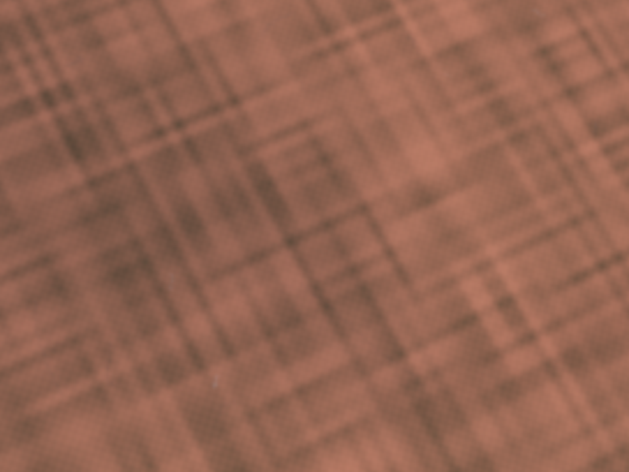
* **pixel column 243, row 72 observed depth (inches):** 10.6
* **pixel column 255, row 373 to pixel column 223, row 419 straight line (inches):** 0.4
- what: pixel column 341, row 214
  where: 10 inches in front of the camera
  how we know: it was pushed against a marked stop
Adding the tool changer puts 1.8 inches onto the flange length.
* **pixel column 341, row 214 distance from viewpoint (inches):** 10
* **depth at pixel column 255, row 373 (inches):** 9.5
